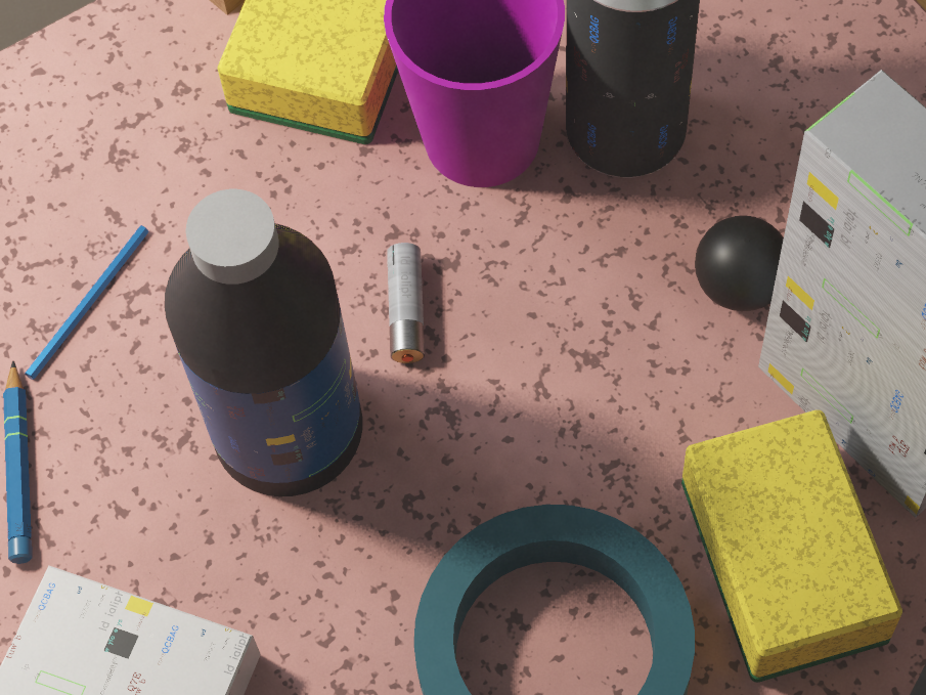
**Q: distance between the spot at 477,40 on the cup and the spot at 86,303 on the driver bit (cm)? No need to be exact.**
20cm

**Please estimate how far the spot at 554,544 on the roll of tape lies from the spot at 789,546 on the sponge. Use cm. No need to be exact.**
9cm

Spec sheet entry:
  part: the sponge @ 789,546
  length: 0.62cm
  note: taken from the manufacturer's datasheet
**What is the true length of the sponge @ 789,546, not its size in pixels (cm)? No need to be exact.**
0.62cm can't be right. It looks like about 9cm.

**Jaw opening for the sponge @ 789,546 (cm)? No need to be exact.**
6cm

